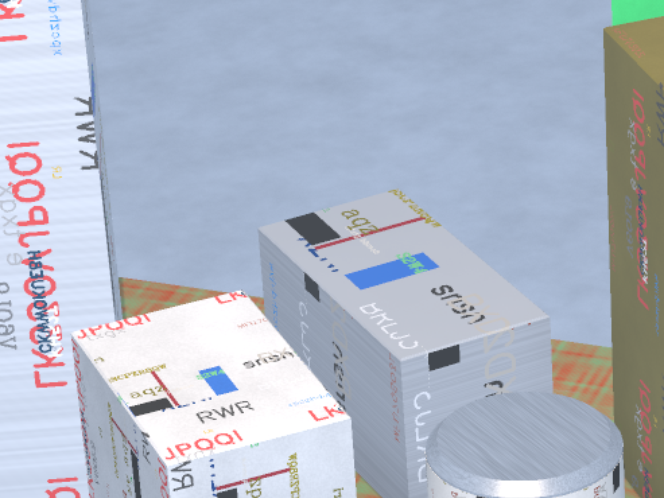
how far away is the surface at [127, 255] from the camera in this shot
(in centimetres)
Its depth is about 301 cm.
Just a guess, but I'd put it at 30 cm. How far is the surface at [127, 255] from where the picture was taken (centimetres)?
Estimated at 301 cm.
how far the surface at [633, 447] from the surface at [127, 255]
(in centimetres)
Roughly 170 cm in a straight line.
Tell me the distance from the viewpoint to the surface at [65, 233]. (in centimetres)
It's about 126 cm away.
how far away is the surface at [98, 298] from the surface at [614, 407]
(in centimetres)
Just about 22 cm.
